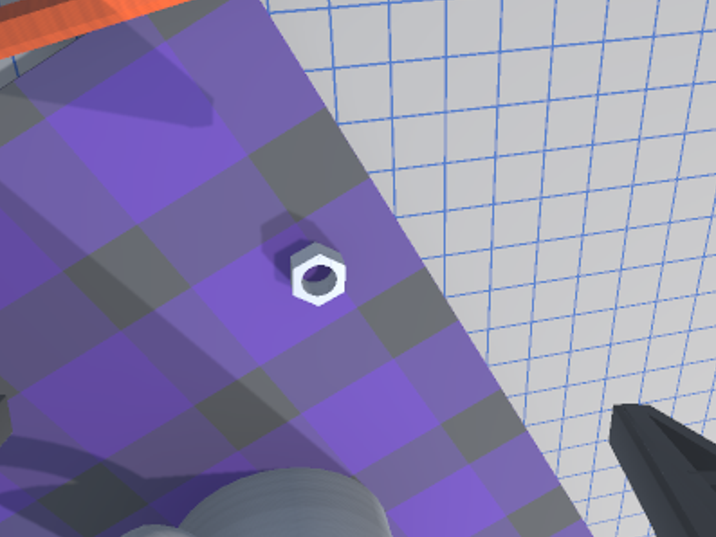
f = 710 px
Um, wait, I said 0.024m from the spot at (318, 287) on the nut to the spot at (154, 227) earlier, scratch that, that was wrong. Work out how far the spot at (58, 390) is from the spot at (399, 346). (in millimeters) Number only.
89
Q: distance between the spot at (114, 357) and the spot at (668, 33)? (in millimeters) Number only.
159
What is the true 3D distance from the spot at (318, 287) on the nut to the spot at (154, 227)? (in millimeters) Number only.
43
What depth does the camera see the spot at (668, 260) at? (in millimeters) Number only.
205
